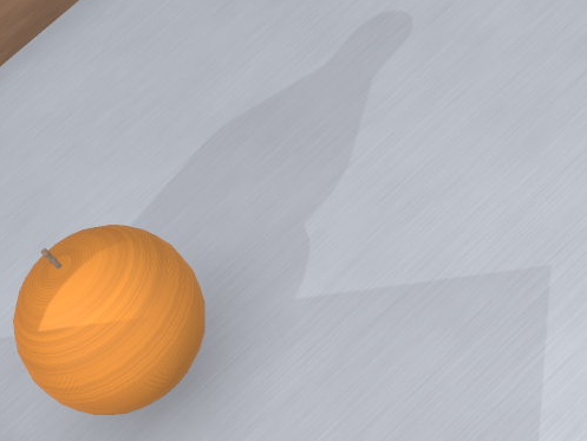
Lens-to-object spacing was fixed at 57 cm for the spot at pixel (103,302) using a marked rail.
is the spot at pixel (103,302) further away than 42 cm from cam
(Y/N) Y
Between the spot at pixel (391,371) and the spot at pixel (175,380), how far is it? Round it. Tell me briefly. Straight line: 12 cm.
